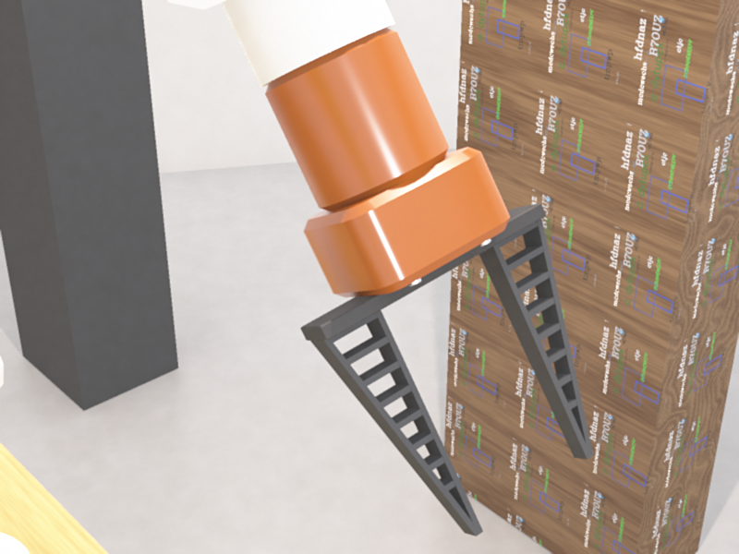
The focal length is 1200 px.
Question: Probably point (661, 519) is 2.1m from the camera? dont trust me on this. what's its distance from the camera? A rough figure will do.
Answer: It's roughly 1.92m from the lens.

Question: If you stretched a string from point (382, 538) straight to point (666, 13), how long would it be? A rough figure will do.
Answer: About 1.05m, straight-line.

